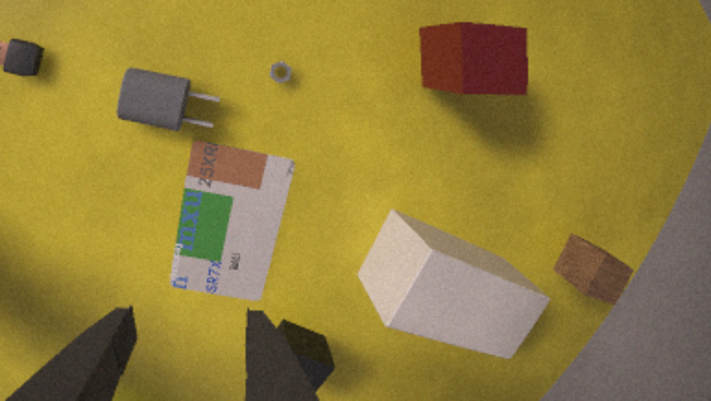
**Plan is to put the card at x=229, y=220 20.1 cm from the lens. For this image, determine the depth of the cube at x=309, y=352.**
Close to 22.6 cm.

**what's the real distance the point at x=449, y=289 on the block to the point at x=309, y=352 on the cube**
~8.8 cm

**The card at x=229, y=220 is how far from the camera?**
Roughly 21.5 cm from the viewpoint.

